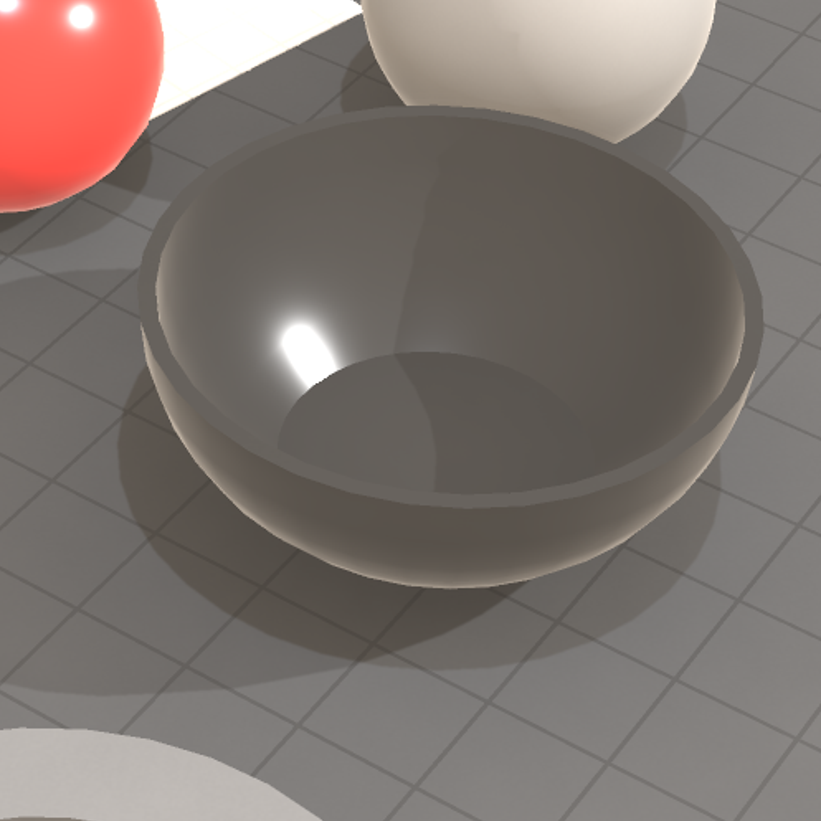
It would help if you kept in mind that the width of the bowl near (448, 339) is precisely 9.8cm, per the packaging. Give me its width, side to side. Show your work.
Actual span = 9.8 cm (as stated)
There's nothing to calculate: the width is 9.8 cm.
